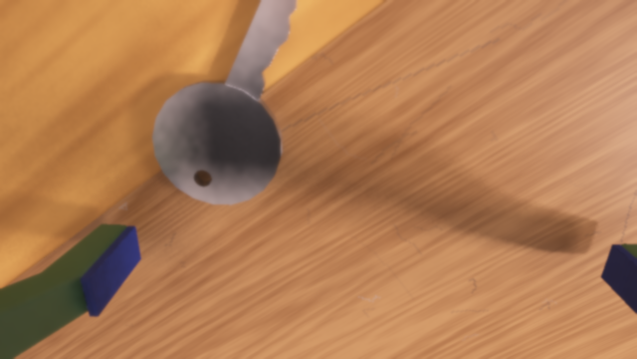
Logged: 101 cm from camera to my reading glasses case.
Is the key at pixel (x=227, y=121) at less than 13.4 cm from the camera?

yes

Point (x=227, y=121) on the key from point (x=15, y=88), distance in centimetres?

4.6 cm

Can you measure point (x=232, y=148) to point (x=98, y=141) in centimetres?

3.1 cm

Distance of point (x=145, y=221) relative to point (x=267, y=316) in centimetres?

4 cm

